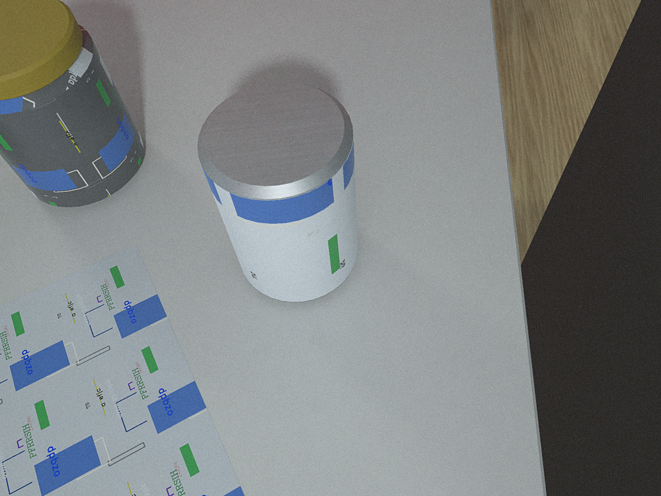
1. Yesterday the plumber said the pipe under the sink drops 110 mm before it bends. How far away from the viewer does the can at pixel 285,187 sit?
I'd say 245 mm.
